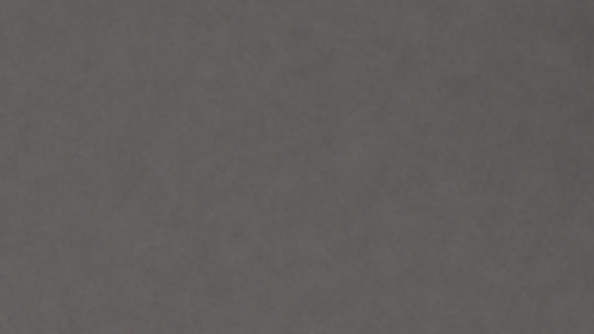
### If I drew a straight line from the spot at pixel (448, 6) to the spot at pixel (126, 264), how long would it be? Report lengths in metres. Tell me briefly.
Straight line: 0.099 meters.

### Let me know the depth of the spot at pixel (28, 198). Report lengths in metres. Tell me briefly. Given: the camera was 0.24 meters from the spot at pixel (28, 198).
Depth: 0.24 meters.

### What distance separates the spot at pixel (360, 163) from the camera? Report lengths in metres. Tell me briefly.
The camera is 0.226 meters from the spot at pixel (360, 163).

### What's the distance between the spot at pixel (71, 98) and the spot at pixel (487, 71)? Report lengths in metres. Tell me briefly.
I get 0.087 meters.

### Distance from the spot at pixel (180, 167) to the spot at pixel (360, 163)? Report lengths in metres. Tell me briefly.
I get 0.039 meters.

